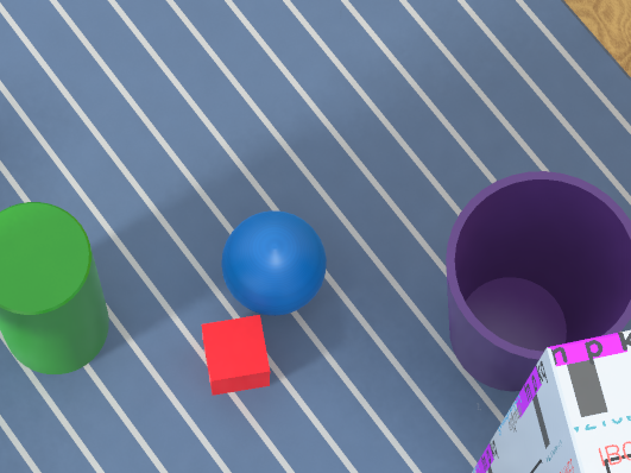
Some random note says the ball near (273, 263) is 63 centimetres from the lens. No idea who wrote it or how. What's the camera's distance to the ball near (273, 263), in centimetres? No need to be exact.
about 65 centimetres
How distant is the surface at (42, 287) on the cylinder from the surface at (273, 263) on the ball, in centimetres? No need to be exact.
about 9 centimetres
